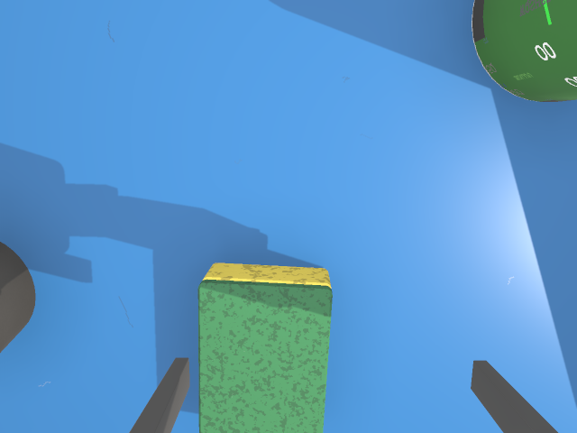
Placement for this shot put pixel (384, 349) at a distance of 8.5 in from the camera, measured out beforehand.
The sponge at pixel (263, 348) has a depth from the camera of 7.3 in.
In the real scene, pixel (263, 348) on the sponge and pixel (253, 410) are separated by 1.3 in, point to point.
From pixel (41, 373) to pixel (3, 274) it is 2.7 in.
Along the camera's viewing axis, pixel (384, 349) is 8.5 in out.
